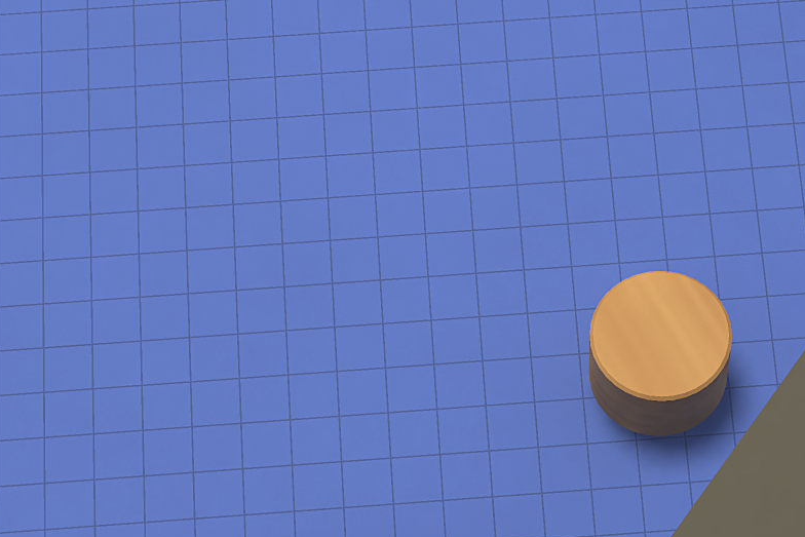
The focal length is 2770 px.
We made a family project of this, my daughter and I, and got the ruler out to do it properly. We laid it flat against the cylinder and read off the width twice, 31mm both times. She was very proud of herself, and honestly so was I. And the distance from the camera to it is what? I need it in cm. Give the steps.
Actual span = 3.1 cm (as stated)
Edges: (590, 351), (729, 355)
Span in pixels = √((729 - 590)² + (355 - 351)²) = 139 px
Distance from the camera = focal length × actual span / span in pixels = 2770 × 3.1 / 139 = 61.8 cm
